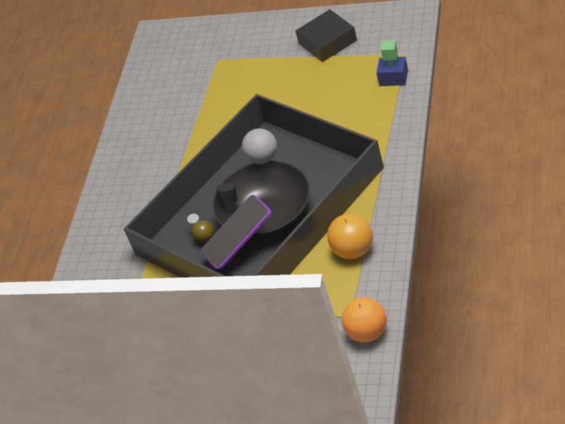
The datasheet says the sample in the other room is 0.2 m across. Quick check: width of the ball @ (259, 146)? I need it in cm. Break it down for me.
Depth ≈ 250.0 cm
Opposite edges: (242, 146), (277, 146)
Size in pixels = 277 - 242 = 35 px
Focal length ≈ 1330 px
Physical size = depth × size in pixels / focal length = 250.0 × 35 / 1330 = 6.6 cm
